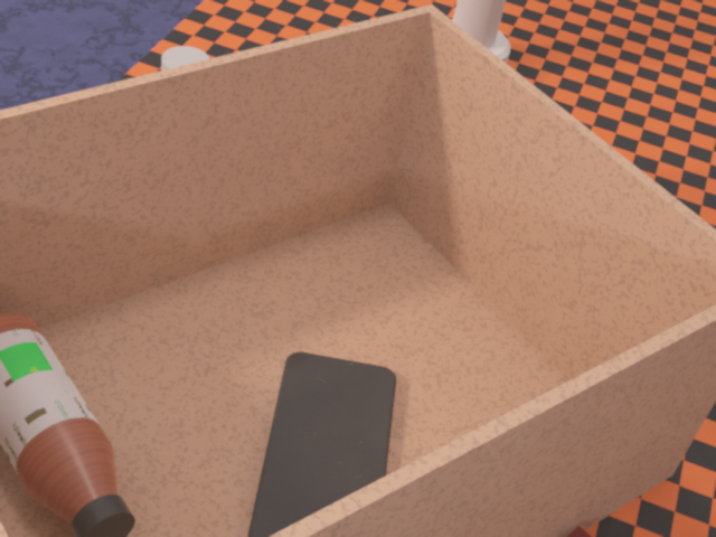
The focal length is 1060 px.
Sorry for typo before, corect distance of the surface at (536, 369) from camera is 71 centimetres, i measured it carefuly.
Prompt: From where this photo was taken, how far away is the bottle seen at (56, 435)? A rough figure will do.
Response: 56 centimetres

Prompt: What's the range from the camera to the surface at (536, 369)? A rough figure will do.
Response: 71 centimetres

